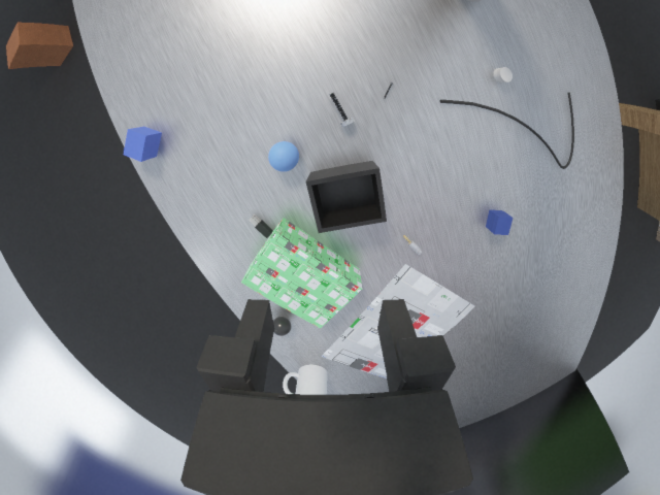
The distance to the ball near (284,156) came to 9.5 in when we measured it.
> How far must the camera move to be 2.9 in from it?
That comes to 6.6 in.
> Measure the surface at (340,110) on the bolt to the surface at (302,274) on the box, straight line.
7.2 in
